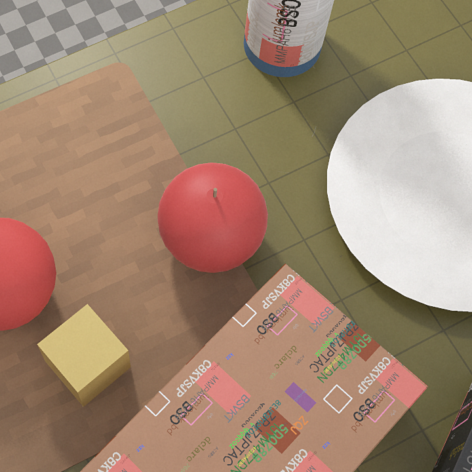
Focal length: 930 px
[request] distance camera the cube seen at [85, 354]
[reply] 624 mm.
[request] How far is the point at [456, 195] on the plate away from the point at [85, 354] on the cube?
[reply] 313 mm.
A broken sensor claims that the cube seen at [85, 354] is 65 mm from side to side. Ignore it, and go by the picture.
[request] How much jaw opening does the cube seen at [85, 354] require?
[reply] 46 mm.
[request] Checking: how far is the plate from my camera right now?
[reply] 716 mm.
